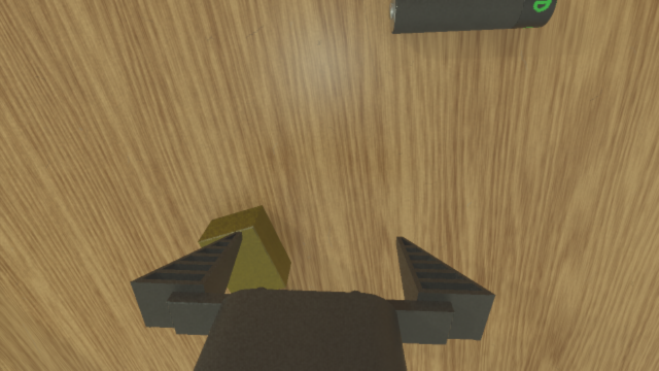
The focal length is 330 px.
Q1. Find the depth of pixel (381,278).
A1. 0.228 meters

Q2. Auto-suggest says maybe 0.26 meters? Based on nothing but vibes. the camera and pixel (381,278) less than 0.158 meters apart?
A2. No

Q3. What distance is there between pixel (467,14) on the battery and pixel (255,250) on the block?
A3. 0.157 meters

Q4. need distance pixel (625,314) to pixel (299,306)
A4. 0.261 meters

